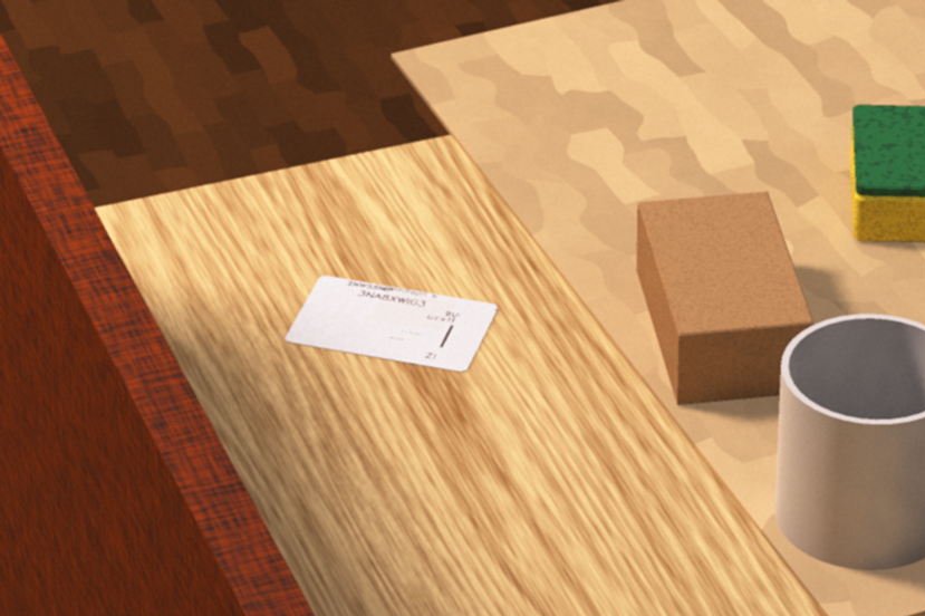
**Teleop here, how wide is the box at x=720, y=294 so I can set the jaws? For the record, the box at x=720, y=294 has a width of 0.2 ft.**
0.2 ft

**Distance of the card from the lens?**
approx. 5.9 ft

